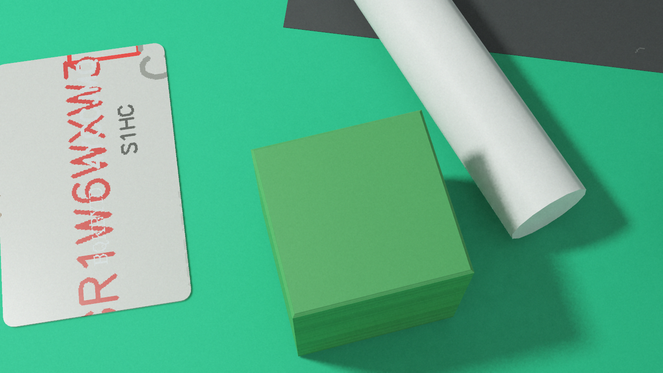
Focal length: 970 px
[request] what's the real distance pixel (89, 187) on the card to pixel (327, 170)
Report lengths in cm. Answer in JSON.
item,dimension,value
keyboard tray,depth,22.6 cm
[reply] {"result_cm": 8.6}
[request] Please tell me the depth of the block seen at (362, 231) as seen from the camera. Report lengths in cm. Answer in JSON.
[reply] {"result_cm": 23.9}
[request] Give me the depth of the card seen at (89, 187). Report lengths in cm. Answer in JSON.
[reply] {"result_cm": 29.2}
